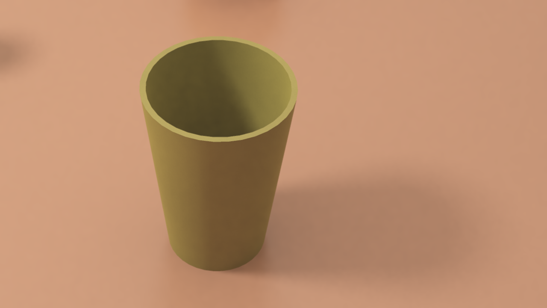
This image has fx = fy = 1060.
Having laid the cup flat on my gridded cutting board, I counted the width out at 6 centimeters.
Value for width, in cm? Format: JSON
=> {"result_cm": 6}
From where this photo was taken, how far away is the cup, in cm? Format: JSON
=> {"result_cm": 45}
